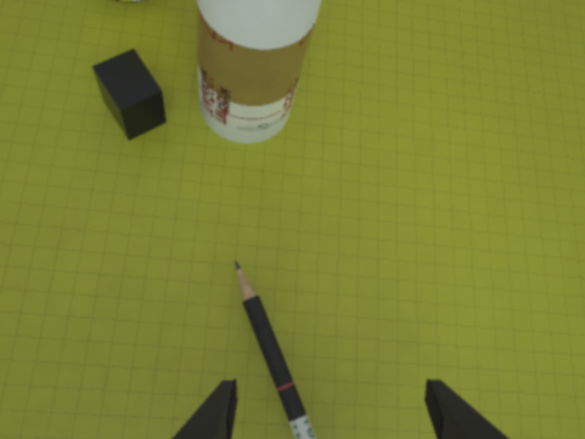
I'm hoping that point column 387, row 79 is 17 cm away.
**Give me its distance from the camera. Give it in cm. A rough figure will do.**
35 cm.

